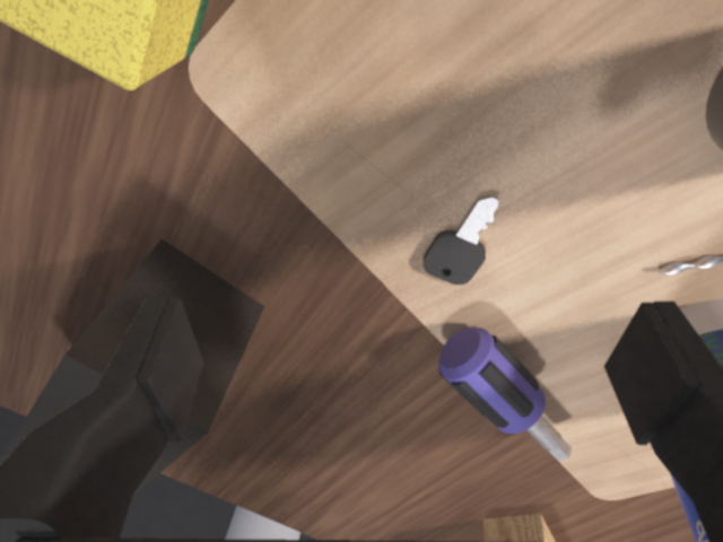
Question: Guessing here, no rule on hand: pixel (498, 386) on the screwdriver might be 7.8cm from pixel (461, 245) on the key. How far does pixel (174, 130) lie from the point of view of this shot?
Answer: Around 17.2cm.

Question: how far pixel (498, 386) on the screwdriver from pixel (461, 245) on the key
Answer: 5.7cm or so.

